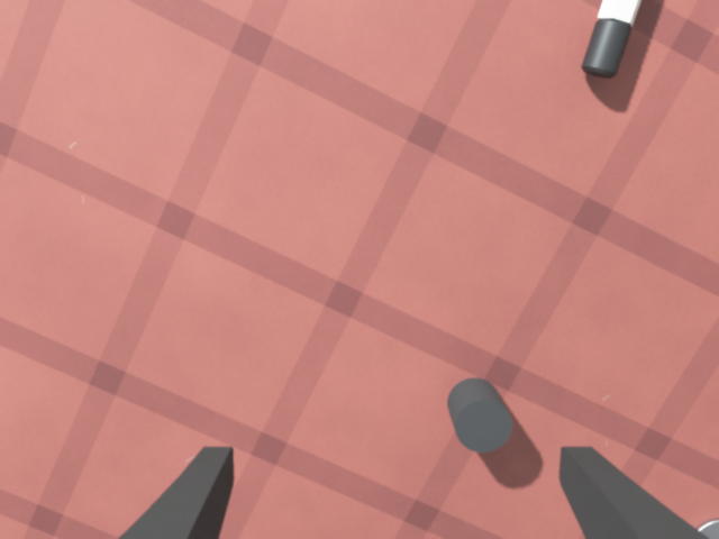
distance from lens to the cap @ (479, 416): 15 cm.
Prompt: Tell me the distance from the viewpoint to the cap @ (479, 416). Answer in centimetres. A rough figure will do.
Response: 15

